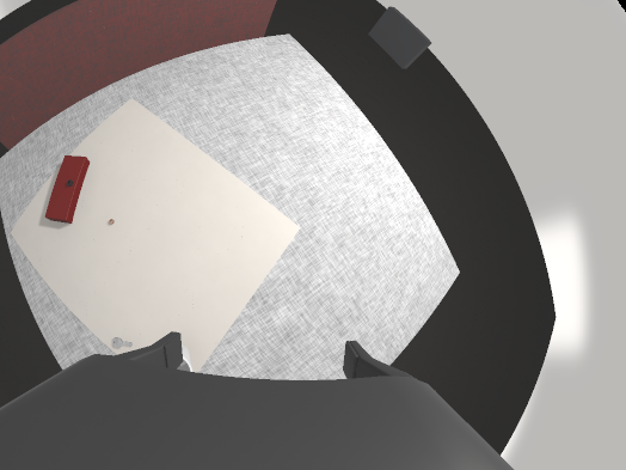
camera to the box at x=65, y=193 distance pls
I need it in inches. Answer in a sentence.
The camera sees the box at x=65, y=193 at a depth of 12.8 inches.
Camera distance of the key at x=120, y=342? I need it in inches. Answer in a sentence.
In camera coordinates, the key at x=120, y=342 has a depth of 13.4 inches.
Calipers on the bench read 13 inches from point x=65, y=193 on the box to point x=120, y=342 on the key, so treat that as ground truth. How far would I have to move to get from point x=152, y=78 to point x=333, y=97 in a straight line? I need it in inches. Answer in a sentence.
The 3D distance between point x=152, y=78 and point x=333, y=97 comes to 21.2 inches.
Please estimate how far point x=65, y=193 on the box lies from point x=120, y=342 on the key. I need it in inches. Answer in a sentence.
As the crow flies, point x=65, y=193 on the box to point x=120, y=342 on the key is 13 inches.
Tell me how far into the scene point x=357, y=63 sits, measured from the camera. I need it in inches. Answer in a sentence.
Relative to the camera, point x=357, y=63 sits at a depth of 85.7 inches.
